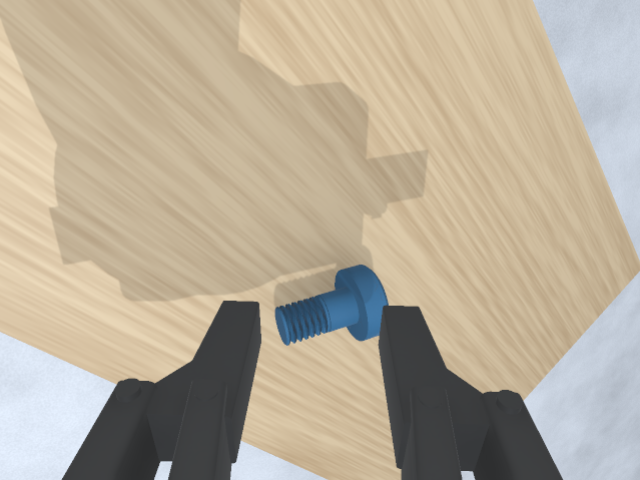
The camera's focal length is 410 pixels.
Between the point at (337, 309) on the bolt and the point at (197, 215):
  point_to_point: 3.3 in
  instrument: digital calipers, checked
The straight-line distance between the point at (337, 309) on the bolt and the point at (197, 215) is 3.3 in.
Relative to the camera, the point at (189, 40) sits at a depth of 6.7 in.
